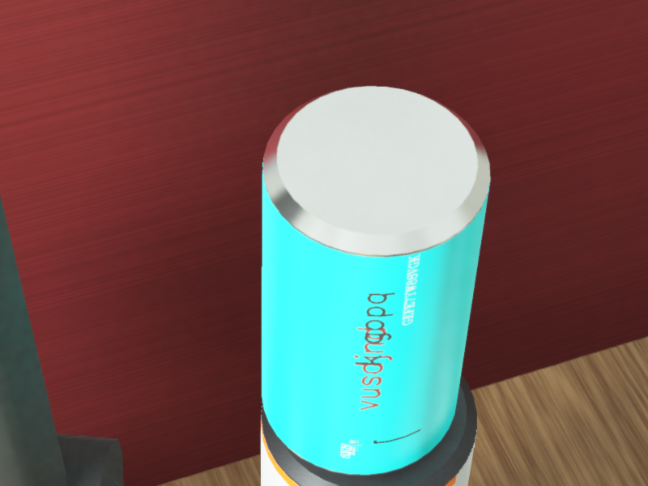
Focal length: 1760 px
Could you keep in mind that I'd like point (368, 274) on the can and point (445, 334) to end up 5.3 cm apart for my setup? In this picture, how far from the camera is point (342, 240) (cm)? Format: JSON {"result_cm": 49}
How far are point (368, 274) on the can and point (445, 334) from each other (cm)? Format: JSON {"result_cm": 4.8}
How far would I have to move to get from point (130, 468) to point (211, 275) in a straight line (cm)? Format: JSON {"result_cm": 17.7}
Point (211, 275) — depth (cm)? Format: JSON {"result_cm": 97.6}
